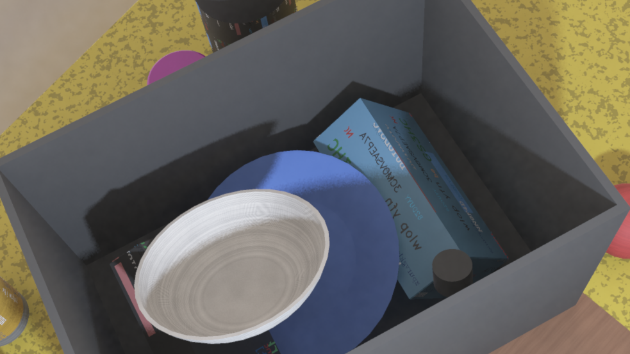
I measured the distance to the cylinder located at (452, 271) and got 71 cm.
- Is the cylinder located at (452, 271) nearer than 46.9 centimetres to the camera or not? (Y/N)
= N
